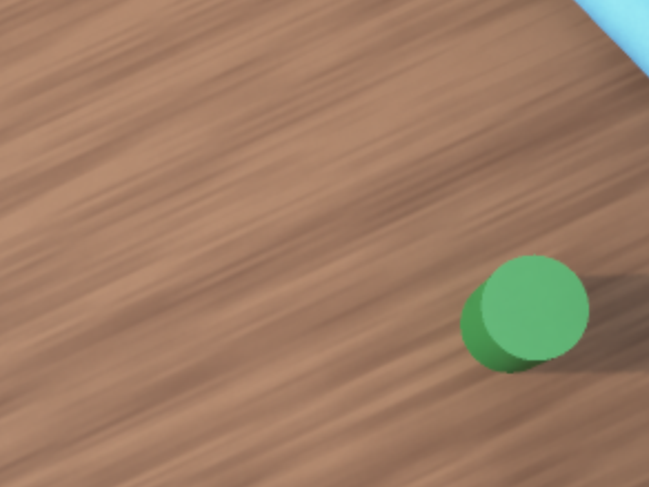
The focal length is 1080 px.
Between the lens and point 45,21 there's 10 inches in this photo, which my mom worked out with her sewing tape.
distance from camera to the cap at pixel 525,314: 8.6 inches
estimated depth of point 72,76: 9.9 inches
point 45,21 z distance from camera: 10 inches
